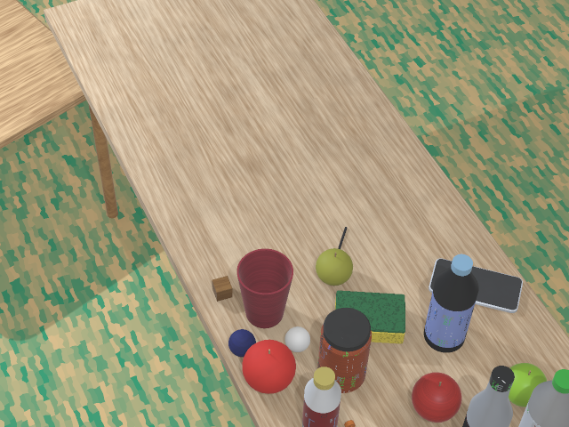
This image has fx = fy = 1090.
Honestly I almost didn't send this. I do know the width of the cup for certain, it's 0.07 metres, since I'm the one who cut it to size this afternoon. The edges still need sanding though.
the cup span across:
0.07 metres
